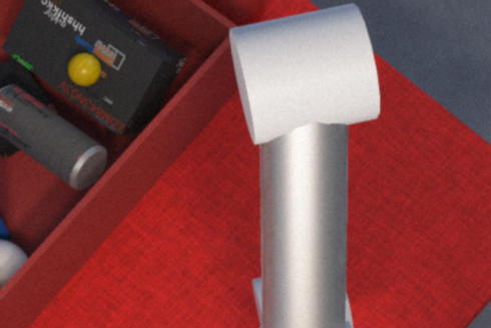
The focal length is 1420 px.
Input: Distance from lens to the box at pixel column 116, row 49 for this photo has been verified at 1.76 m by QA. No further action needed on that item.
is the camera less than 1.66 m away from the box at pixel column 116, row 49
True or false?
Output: False.
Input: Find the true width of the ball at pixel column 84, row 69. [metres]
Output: Roughly 0.04 m.
